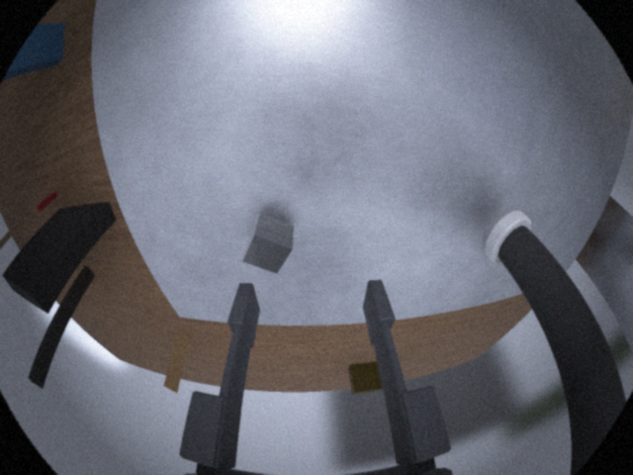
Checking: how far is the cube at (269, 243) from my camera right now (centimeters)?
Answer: 18.2 cm
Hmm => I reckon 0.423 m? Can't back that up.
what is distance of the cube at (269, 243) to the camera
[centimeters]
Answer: 18.2 cm
